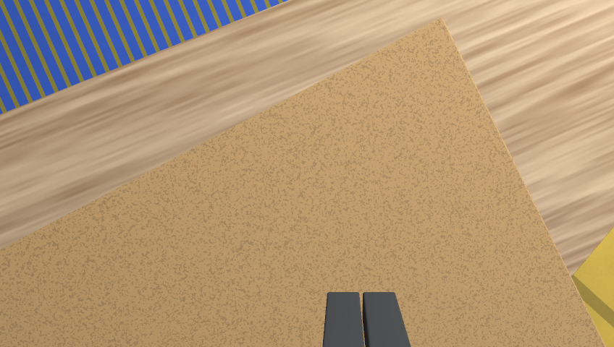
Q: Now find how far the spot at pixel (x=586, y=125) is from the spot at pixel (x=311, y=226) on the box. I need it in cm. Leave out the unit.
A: 15.4
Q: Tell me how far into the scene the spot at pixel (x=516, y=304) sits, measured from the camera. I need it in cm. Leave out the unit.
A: 19.9
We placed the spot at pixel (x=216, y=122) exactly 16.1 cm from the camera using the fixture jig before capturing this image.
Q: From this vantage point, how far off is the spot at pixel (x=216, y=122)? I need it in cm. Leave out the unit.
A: 16.1
